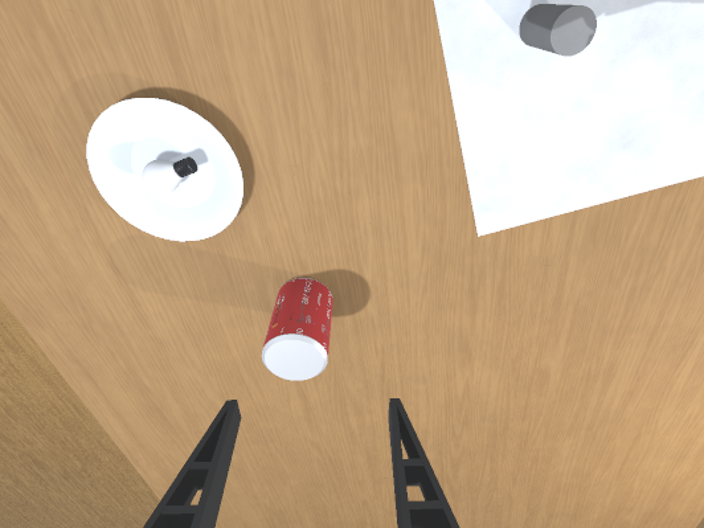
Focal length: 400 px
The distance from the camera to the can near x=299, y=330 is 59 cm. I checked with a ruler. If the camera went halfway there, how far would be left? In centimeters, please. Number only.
29.5
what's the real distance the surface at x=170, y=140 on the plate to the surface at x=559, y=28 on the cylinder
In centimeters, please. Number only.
50.3
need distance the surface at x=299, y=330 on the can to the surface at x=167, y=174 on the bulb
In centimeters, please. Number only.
28.6
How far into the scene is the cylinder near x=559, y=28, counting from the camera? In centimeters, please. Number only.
39.6
